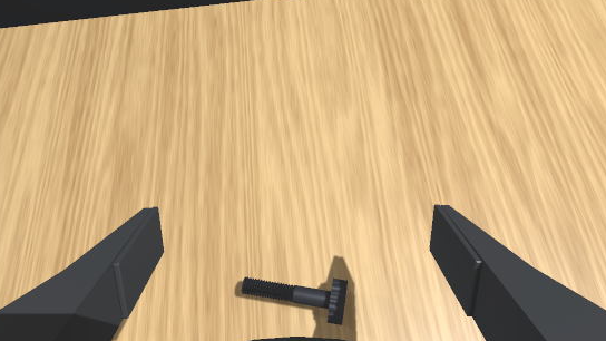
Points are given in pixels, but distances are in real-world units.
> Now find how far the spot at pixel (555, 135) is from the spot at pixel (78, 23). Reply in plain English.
My estimate is 304 mm.
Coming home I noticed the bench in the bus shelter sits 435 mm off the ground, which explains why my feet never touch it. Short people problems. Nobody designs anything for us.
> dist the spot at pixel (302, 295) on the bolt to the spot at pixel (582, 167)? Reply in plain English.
That's roughly 158 mm.
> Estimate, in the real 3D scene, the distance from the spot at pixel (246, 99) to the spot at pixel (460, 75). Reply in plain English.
~126 mm
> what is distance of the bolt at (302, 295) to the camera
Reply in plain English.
Looks like 191 mm.
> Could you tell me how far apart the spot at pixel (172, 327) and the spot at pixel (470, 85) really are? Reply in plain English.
I get 206 mm.
